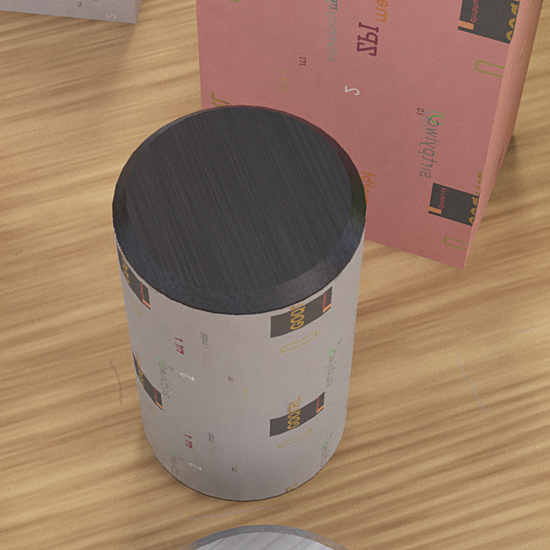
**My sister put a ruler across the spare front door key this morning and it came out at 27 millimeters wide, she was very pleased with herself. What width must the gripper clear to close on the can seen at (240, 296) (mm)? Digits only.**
64

